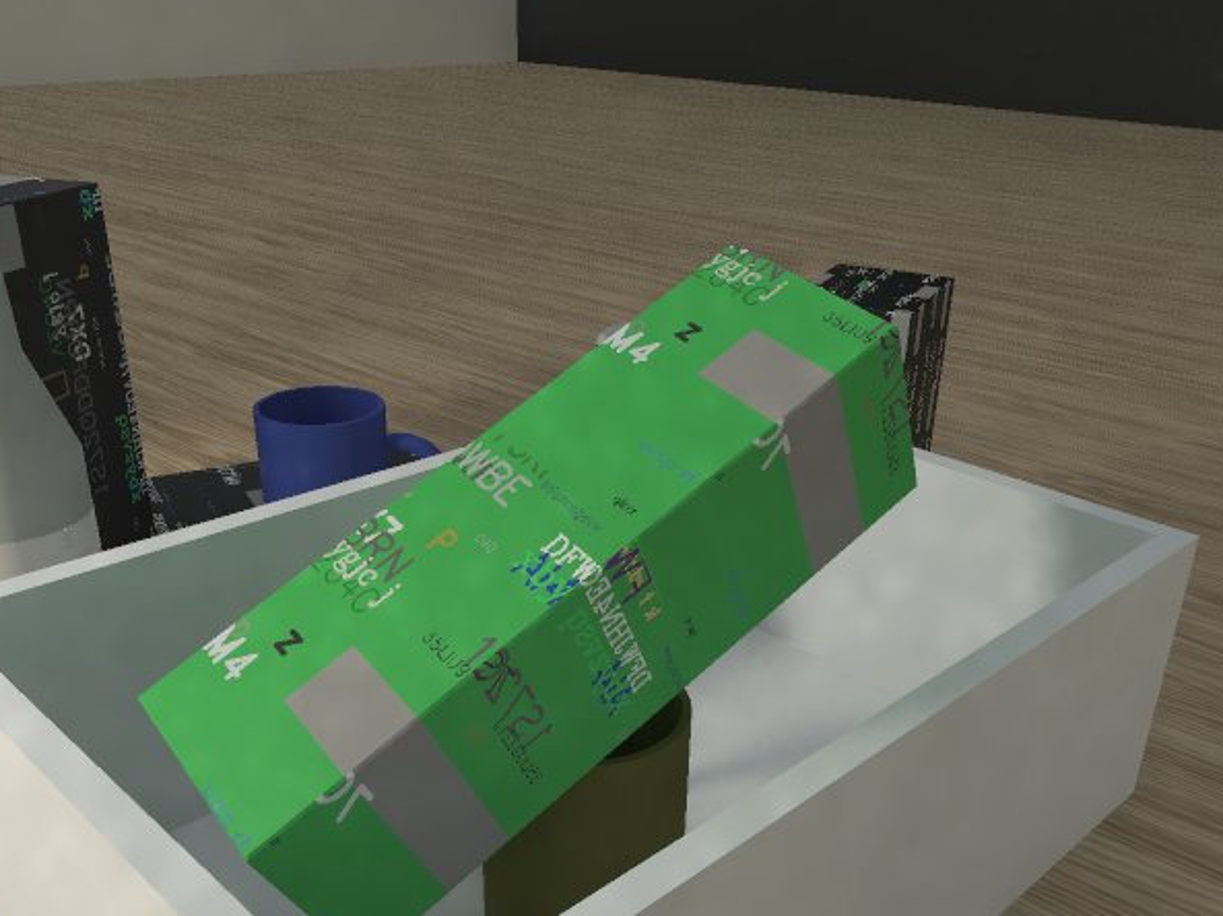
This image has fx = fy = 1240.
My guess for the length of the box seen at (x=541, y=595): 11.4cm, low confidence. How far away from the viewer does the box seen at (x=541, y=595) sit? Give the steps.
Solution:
Real size ~ 22.1 cm
Opposite edges: (235, 843), (898, 333)
Size in pixels = sqrt((898 - 235)**2 + (843 - 333)**2) = 836 px
Distance from the camera = focal length * real size / size in pixels = 1240 * 22.1 / 836 = 32.8 cm
